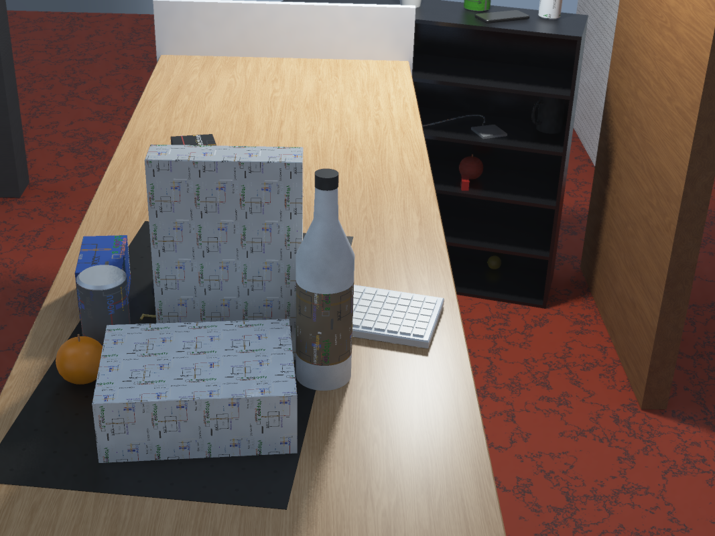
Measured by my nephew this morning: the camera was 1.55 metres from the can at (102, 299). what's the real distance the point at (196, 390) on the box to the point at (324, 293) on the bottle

0.23 metres

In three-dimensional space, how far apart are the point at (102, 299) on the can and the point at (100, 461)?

0.26 metres

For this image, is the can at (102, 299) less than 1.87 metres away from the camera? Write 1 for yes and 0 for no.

1

